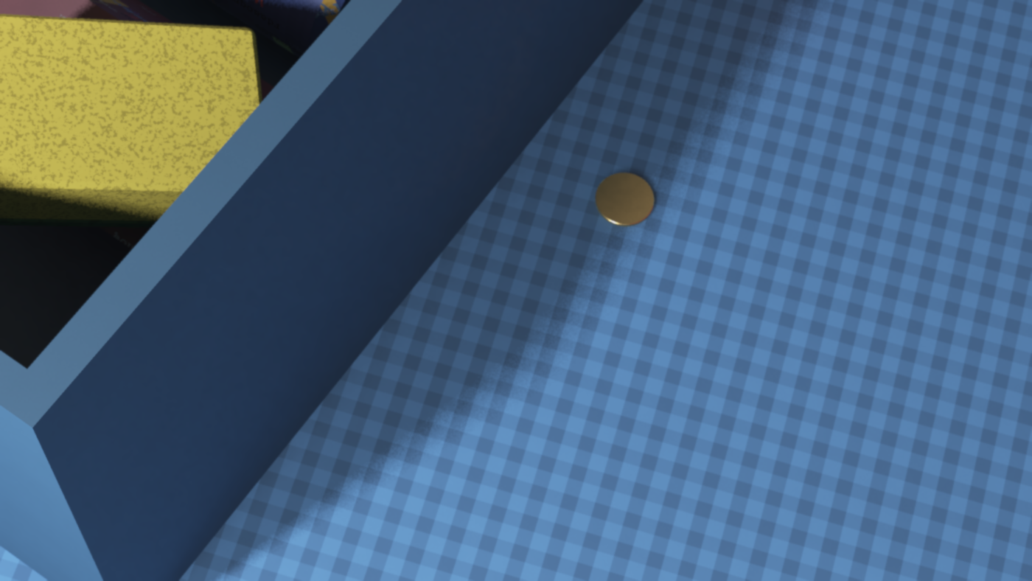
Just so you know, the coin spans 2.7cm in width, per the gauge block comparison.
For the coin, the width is 2.7cm.
